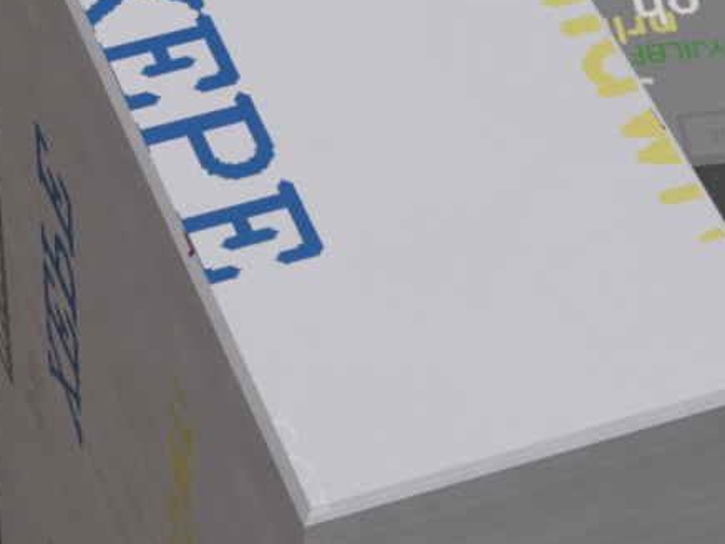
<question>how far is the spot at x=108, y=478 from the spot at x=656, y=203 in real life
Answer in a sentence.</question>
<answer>The 3D distance between the spot at x=656, y=203 and the spot at x=108, y=478 comes to 6.9 centimetres.</answer>
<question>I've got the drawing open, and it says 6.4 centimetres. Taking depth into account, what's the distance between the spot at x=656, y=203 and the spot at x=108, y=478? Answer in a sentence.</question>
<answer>The distance from the spot at x=656, y=203 to the spot at x=108, y=478 is 6.4 centimetres.</answer>
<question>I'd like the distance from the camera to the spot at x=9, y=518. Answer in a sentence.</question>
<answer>The spot at x=9, y=518 sits 32.6 centimetres from the camera.</answer>
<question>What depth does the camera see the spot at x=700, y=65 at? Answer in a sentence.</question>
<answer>The depth of the spot at x=700, y=65 is 36.3 centimetres.</answer>
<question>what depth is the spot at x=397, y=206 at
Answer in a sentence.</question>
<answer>The range from the camera to the spot at x=397, y=206 is 22 centimetres.</answer>
